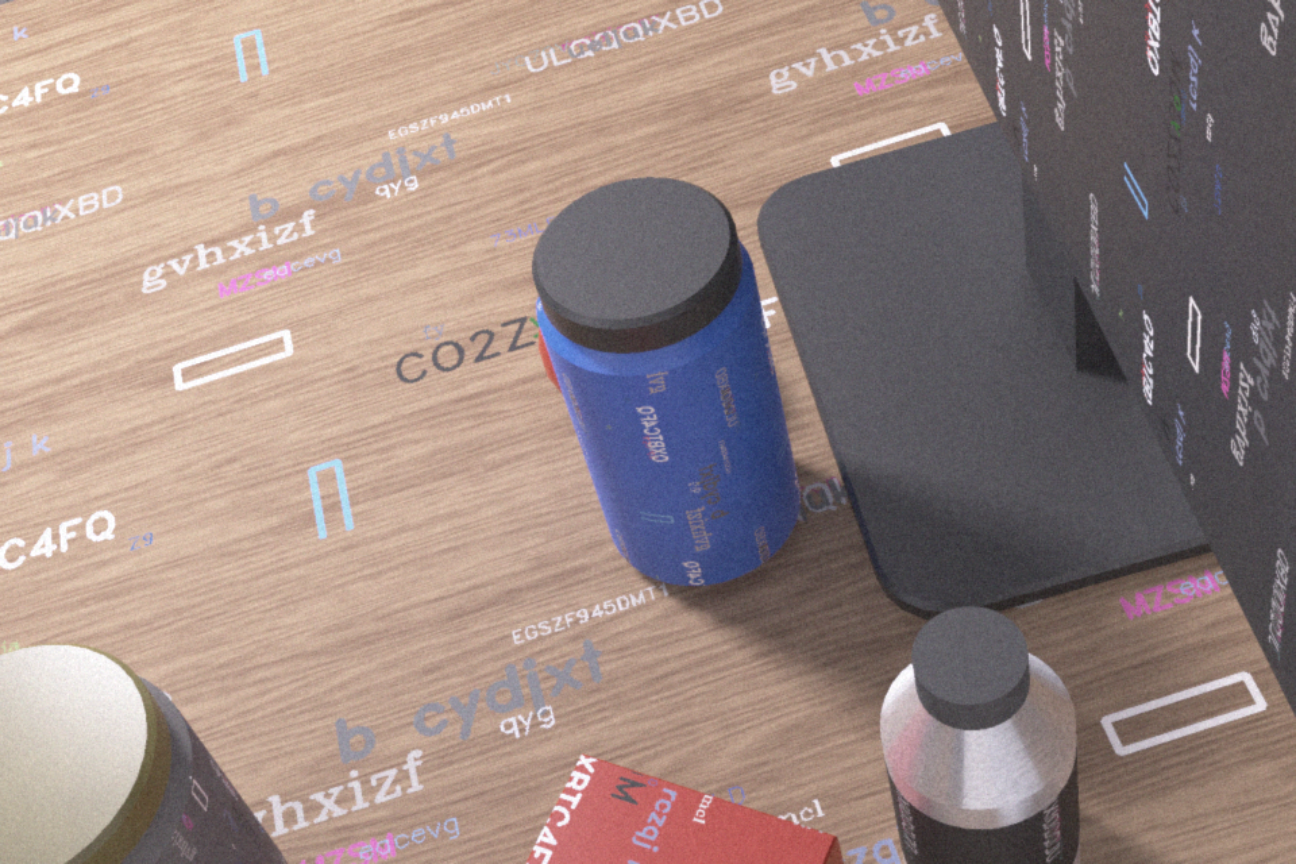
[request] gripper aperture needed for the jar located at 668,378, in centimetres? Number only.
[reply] 6.7
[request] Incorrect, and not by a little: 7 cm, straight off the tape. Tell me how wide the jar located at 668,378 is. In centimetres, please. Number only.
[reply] 7
